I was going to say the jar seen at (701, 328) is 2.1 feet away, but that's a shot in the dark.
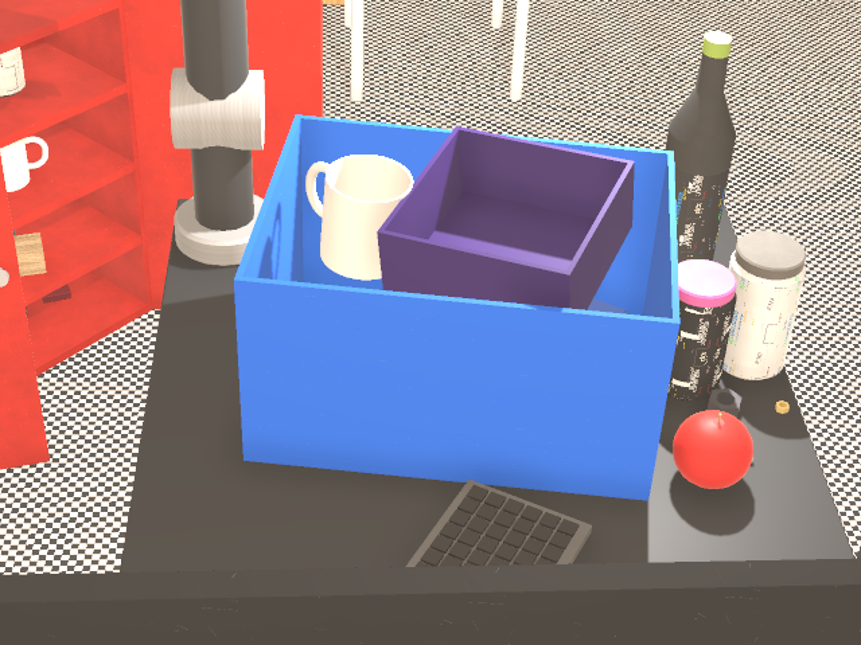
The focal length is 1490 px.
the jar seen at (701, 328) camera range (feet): 5
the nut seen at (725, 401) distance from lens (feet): 5.2
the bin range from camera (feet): 5
